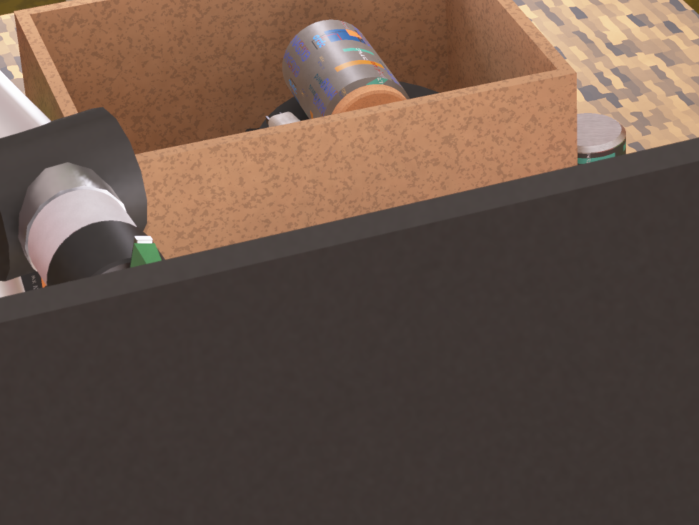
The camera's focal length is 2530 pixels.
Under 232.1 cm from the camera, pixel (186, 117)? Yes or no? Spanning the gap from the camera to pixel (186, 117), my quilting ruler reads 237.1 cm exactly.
no
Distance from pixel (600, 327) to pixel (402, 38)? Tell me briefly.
As the crow flies, pixel (402, 38) to pixel (600, 327) is 118.1 cm.
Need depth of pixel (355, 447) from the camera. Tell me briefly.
The depth of pixel (355, 447) is 123.3 cm.
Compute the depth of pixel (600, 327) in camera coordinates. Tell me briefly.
Pixel (600, 327) sits 124.8 cm from the camera.
